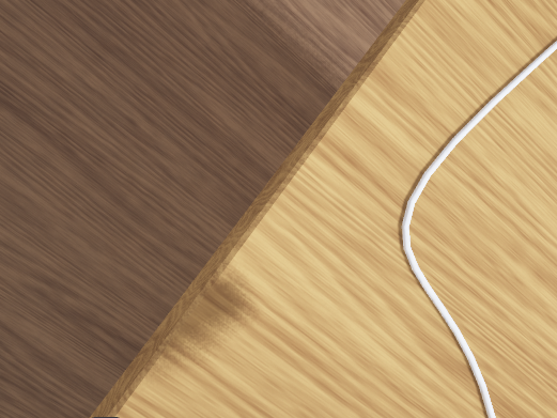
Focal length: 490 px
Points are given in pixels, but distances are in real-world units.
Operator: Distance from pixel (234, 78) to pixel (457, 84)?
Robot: 91.9 centimetres
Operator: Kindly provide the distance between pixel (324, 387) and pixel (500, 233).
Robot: 11.3 centimetres
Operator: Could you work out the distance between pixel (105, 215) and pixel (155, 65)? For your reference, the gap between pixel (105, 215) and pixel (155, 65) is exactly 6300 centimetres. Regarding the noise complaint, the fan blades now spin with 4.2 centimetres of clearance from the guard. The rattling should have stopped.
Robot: 6300 centimetres can't be right. It looks like about 33.6 centimetres.
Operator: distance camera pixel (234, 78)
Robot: 109.9 centimetres
